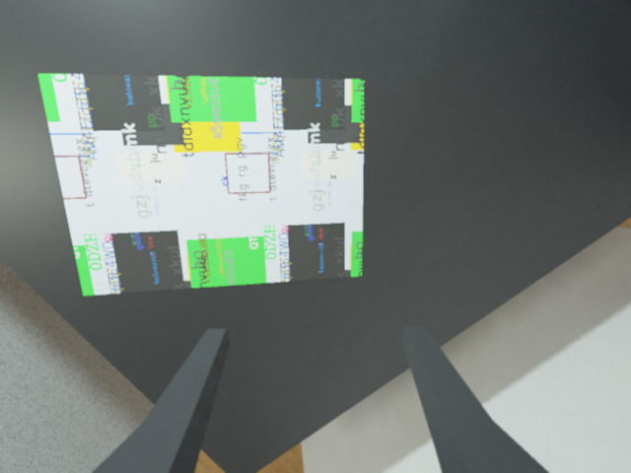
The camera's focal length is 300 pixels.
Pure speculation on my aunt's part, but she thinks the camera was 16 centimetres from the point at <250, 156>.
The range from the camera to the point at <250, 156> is 30.2 centimetres.
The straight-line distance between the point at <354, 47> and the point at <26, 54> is 29.4 centimetres.
